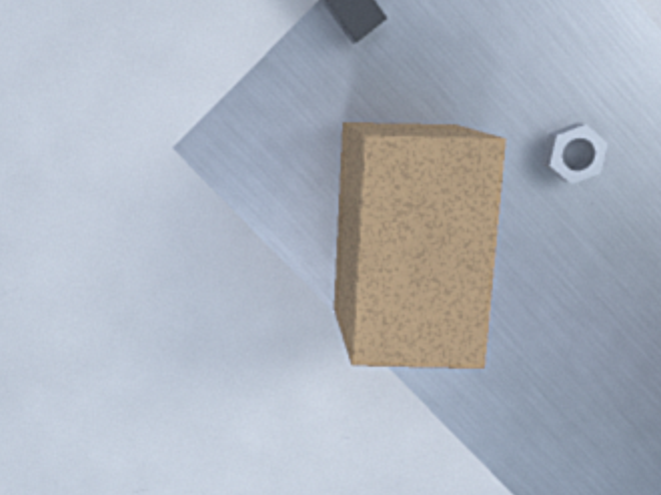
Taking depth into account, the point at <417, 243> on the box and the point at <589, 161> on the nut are 0.135 m apart.
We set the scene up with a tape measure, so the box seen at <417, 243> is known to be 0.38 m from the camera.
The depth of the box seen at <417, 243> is 0.38 m.
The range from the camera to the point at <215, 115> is 0.458 m.
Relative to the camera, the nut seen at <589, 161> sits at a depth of 0.468 m.
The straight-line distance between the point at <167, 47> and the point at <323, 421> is 0.215 m.
